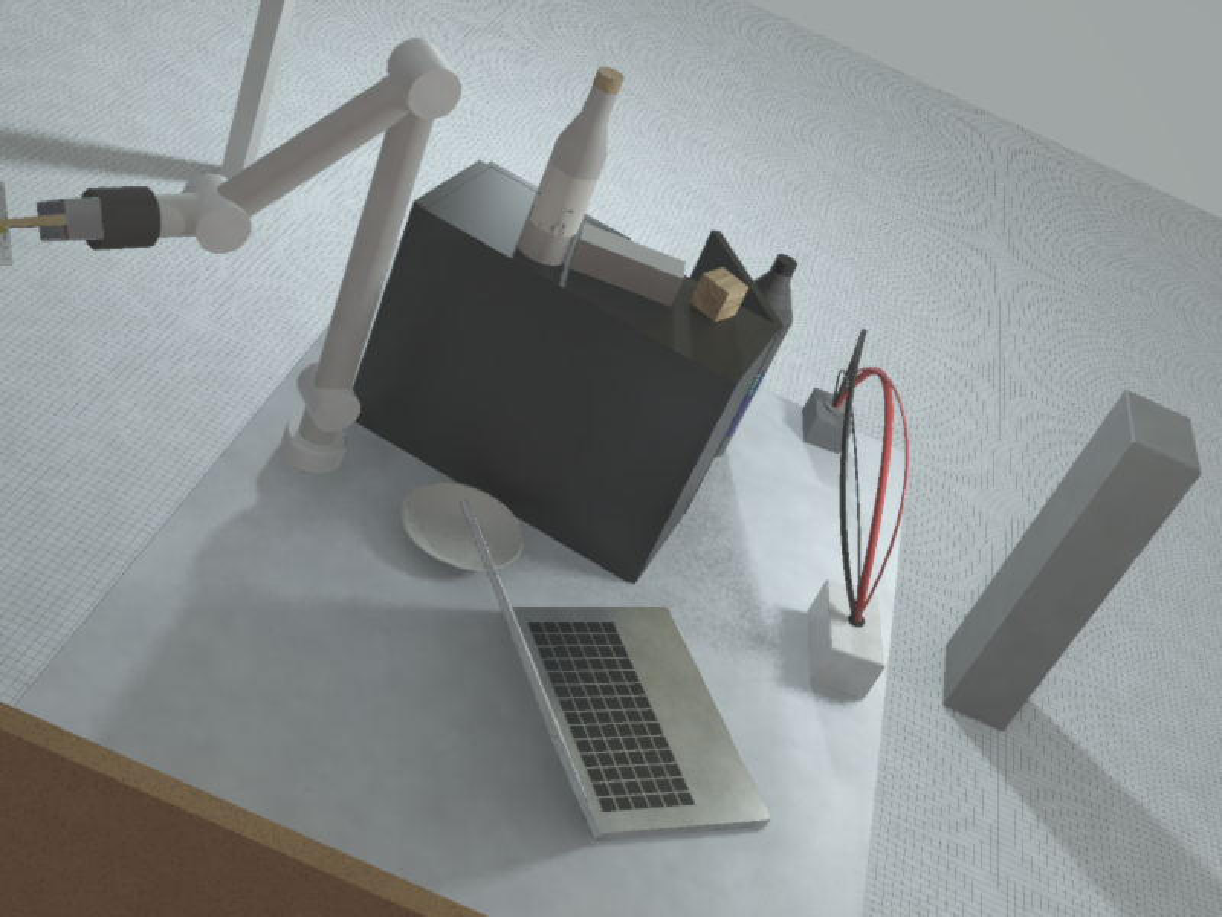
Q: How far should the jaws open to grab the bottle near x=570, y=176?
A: 6 centimeters.
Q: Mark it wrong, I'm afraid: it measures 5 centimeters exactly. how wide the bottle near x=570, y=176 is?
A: 5 centimeters.
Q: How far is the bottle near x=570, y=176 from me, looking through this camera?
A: 140 centimeters.
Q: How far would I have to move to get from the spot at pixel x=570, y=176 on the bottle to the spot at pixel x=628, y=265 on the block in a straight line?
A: 11 centimeters.
